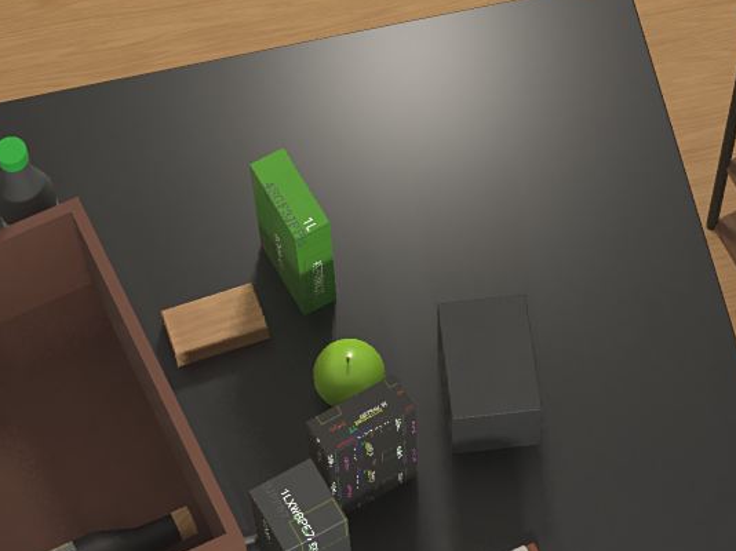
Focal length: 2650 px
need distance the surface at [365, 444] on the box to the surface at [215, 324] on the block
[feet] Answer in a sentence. Going straight from the surface at [365, 444] on the box to the surface at [215, 324] on the block covers 0.9 feet.
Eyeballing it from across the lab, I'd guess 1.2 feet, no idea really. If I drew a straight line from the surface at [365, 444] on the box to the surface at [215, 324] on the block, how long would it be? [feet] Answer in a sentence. Between the surface at [365, 444] on the box and the surface at [215, 324] on the block, the distance is 0.9 feet.
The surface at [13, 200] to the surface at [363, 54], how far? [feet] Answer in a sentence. A string stretched from the surface at [13, 200] to the surface at [363, 54] would measure 1.5 feet.
